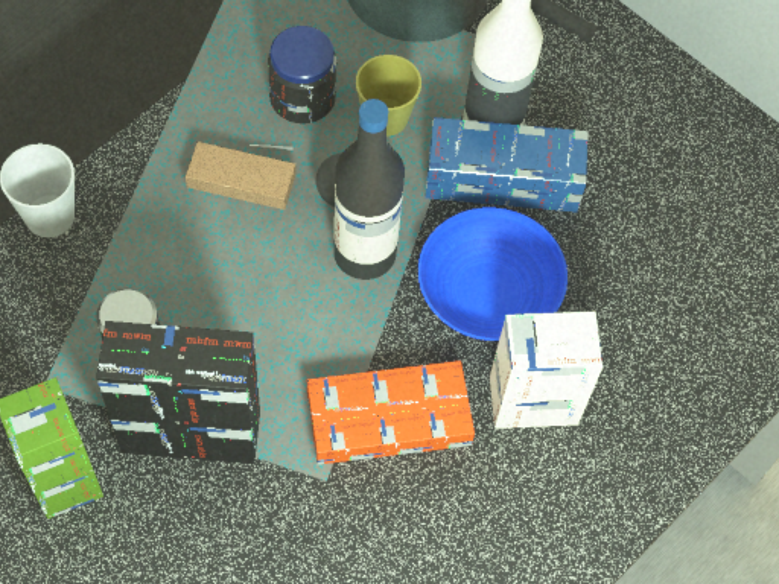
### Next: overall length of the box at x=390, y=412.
0.18m

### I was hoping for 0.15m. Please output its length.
0.18m

